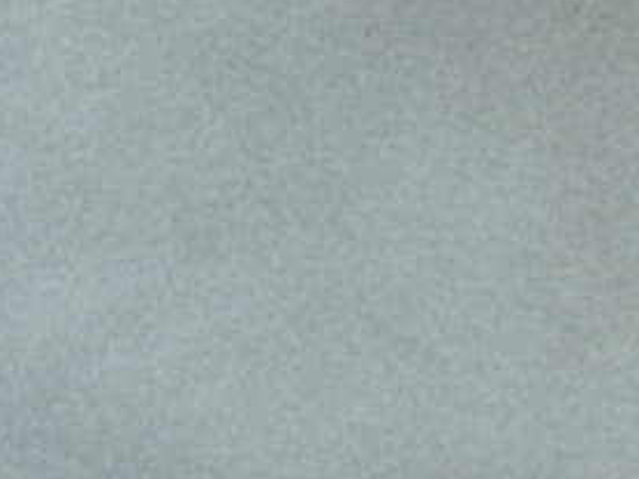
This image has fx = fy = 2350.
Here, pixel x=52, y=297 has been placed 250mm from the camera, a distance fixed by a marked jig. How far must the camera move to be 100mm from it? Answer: That would be 150mm.
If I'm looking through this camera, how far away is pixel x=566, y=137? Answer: Depth: 246mm.
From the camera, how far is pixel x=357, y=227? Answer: Depth: 248mm.
